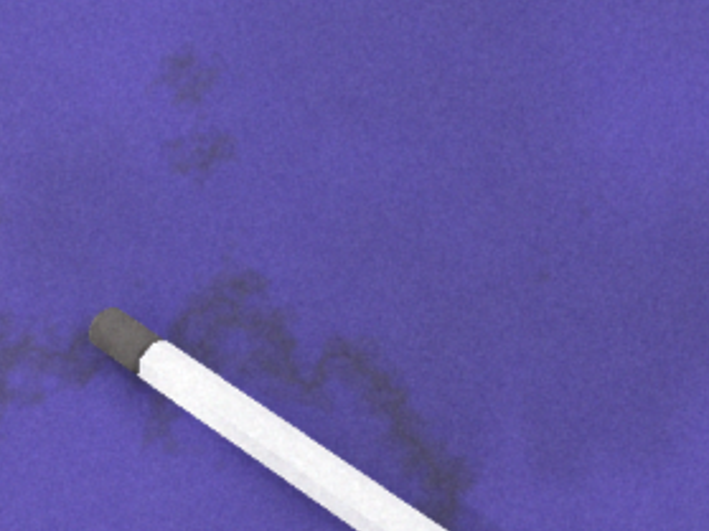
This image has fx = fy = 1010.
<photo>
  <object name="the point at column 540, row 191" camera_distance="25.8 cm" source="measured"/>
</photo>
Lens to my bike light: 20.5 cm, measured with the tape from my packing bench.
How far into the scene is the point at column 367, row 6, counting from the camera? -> ~29.4 cm
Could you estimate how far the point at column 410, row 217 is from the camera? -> ~25.9 cm
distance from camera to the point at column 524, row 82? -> ~27.5 cm
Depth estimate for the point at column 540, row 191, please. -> 25.8 cm
